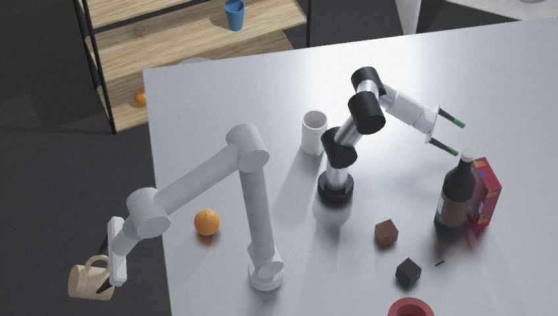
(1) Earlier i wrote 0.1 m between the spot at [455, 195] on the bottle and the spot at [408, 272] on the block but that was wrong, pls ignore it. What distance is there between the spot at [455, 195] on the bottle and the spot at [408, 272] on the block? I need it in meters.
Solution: approx. 0.22 m
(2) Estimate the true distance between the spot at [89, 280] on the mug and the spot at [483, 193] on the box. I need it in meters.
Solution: approx. 0.97 m
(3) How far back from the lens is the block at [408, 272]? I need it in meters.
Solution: approx. 2.17 m
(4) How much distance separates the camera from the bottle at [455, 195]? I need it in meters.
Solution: approx. 2.15 m
